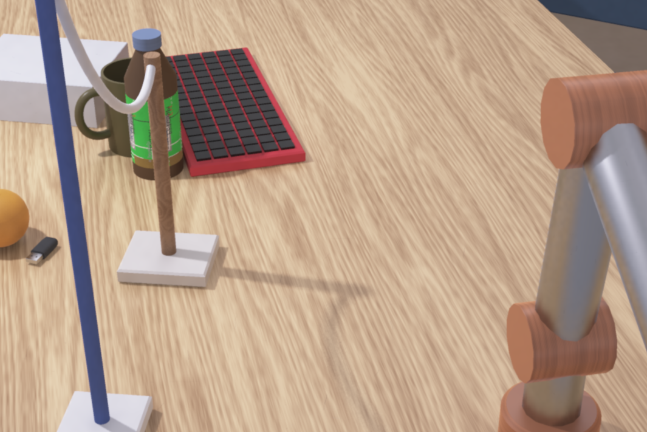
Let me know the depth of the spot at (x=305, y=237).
Around 115.8 cm.
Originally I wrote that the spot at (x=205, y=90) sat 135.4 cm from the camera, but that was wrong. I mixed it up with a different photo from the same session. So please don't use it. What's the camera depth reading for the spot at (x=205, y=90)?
Around 140.7 cm.
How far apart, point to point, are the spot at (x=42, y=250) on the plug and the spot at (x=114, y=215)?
Around 9.8 cm.
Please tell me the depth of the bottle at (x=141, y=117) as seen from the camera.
Around 121.7 cm.
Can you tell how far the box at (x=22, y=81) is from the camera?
Around 134.4 cm.
